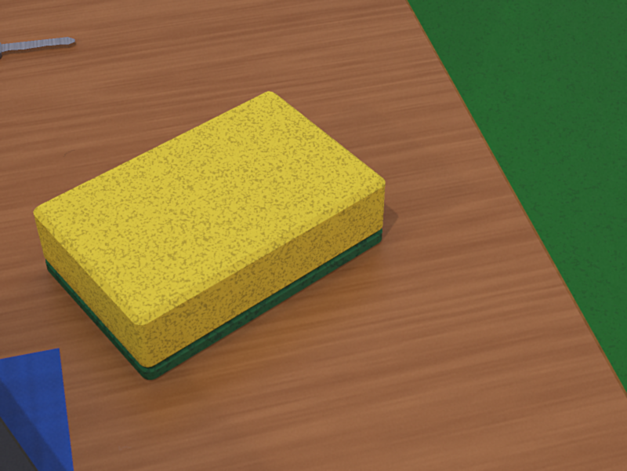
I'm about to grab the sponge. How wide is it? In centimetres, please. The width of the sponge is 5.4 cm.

5.4 cm

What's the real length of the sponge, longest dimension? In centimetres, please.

8.1 cm

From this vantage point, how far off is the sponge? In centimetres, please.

28.4 cm

